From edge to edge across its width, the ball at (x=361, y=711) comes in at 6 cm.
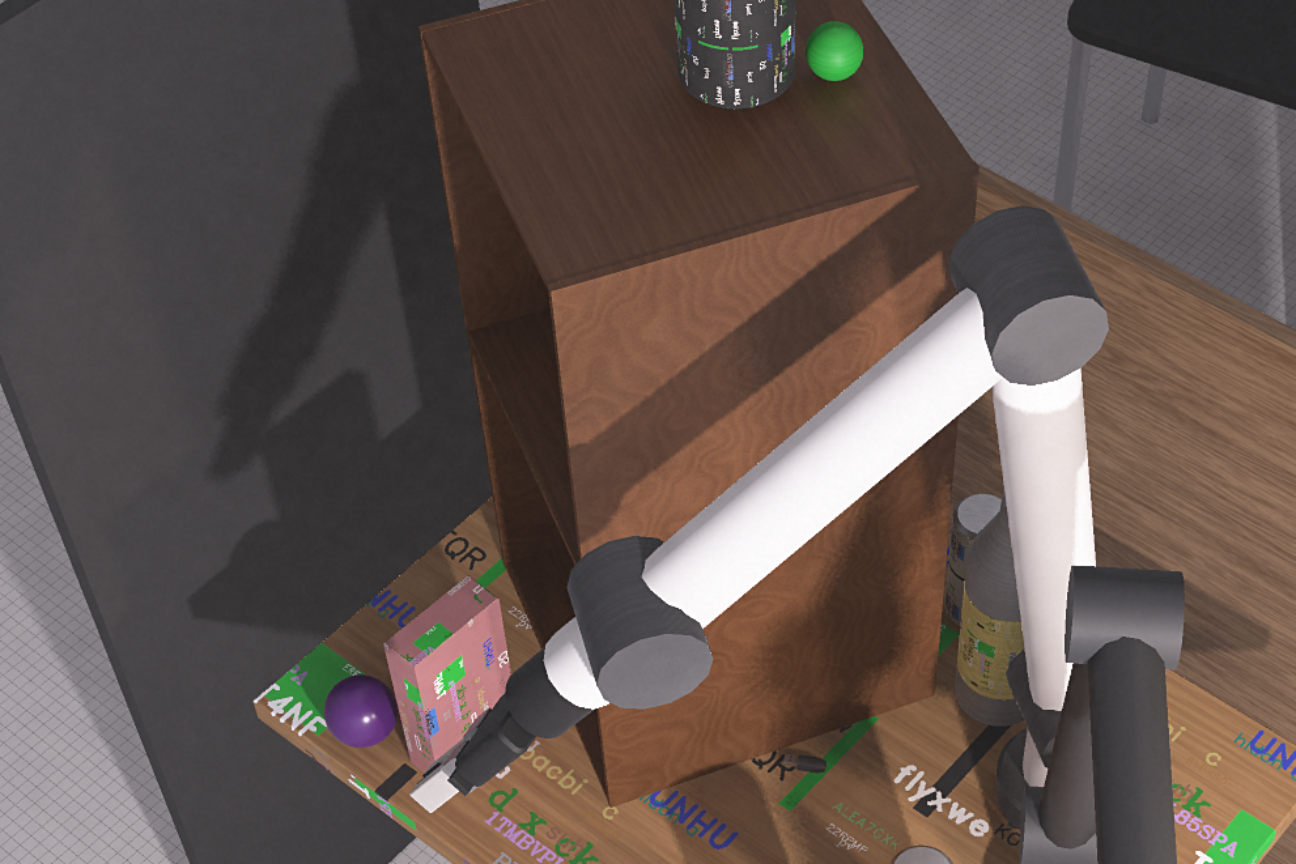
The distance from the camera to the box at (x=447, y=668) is 187 cm.
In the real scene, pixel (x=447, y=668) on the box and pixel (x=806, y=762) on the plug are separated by 32 cm, point to point.
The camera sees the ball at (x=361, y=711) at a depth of 194 cm.
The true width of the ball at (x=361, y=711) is 6 cm.
